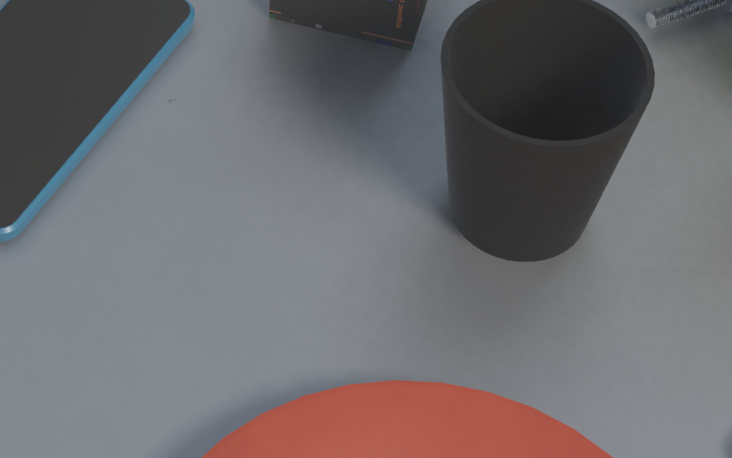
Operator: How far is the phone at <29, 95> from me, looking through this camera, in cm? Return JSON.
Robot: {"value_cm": 91.6}
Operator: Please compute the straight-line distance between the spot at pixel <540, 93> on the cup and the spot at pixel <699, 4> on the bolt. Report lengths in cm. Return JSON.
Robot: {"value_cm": 12.2}
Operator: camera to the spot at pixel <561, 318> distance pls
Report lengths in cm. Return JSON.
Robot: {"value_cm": 87.4}
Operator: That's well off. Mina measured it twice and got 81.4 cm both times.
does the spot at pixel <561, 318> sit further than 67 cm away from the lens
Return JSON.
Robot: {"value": true}
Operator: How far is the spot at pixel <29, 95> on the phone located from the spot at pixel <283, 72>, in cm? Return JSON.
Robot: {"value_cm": 10.5}
